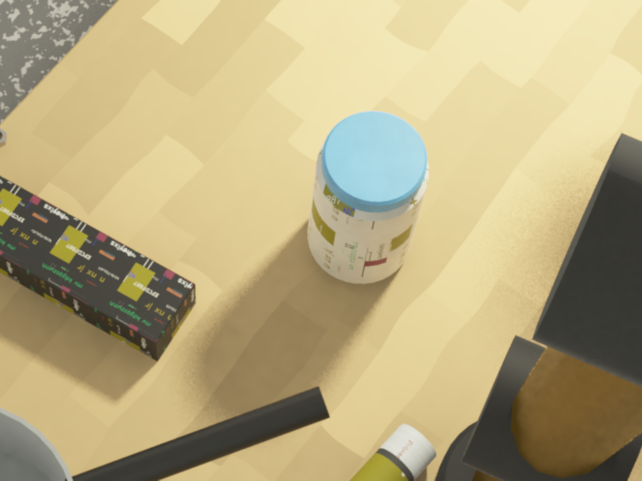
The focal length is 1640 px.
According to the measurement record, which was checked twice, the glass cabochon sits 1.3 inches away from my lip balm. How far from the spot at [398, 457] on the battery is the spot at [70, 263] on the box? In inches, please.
10.6 inches

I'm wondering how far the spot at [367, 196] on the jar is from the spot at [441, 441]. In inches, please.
7.8 inches

